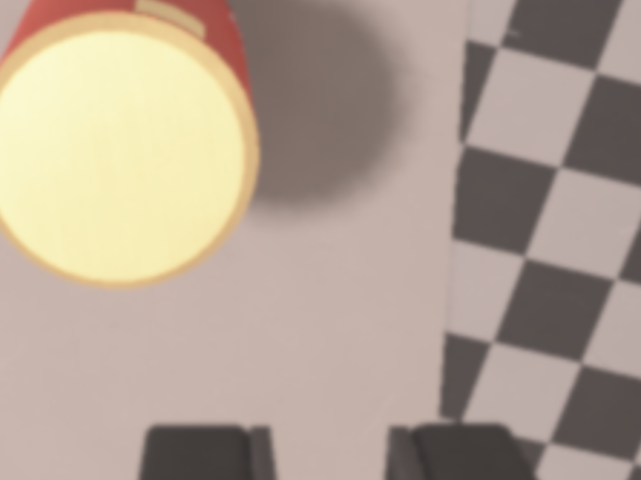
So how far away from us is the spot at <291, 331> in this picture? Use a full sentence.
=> The spot at <291, 331> is at a depth of 19.7 inches.
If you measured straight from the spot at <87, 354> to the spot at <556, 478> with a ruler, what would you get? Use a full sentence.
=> A string stretched from the spot at <87, 354> to the spot at <556, 478> would measure 7.1 inches.
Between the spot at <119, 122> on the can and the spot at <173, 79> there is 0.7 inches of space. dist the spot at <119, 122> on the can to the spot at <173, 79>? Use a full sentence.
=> The spot at <119, 122> on the can and the spot at <173, 79> are 0.7 inches apart.
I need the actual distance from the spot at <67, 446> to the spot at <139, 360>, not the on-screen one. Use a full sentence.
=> The segment joining the spot at <67, 446> and the spot at <139, 360> has a length of 1.8 inches.
